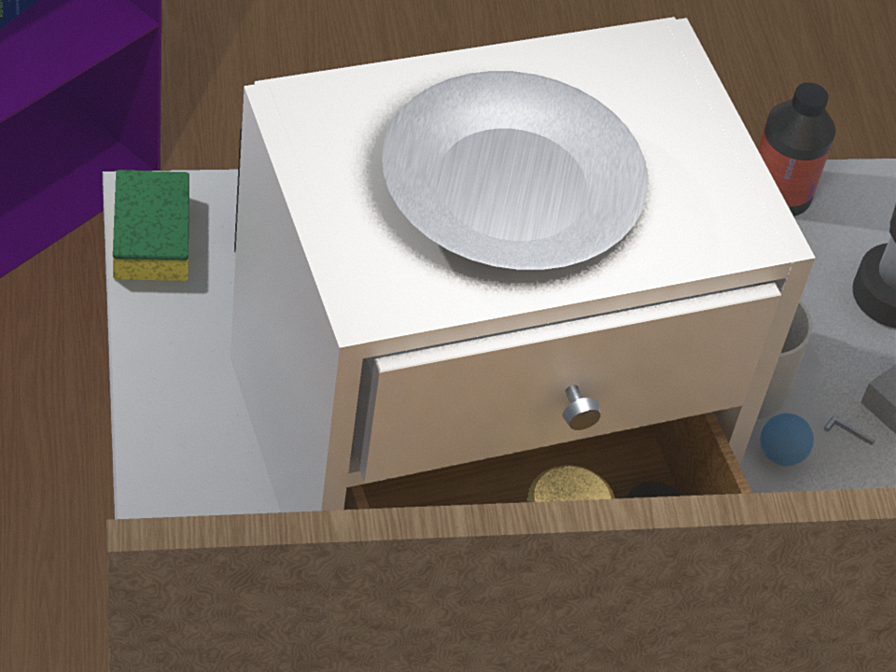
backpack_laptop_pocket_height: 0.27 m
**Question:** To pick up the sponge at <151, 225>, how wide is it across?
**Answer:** roughly 0.06 m

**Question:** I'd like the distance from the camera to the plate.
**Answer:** roughly 1.62 m

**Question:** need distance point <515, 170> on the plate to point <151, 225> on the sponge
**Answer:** roughly 0.44 m

